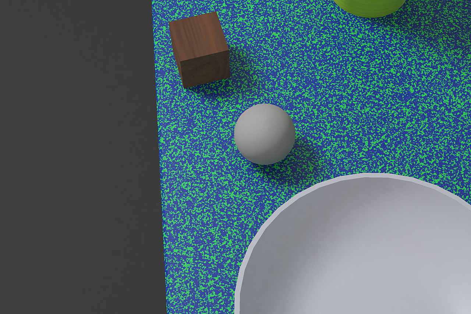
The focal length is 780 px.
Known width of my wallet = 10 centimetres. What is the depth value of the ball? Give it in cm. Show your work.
Real size ≈ 3.9 cm
Endpoints: (234, 134), (295, 134)
Apparent size = 295 − 234 = 61 px
Depth = focal length × real size ÷ apparent size = 780 × 3.9 ÷ 61 = 49.9 cm
